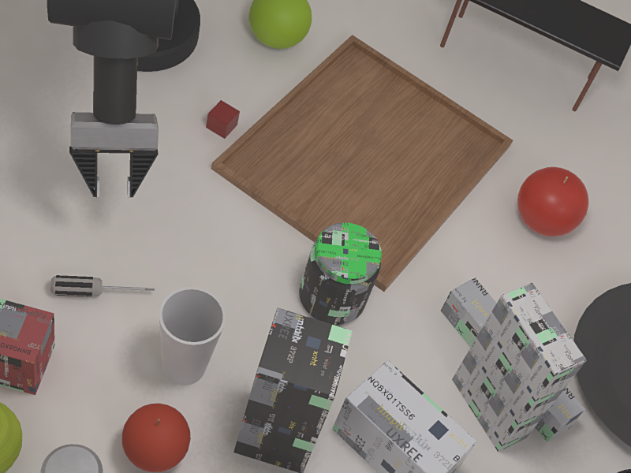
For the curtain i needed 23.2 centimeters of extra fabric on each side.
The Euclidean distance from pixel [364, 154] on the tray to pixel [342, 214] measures 9.8 centimeters.
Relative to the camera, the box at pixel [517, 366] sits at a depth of 114.2 centimeters.
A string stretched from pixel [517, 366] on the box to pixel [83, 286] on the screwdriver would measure 46.3 centimeters.
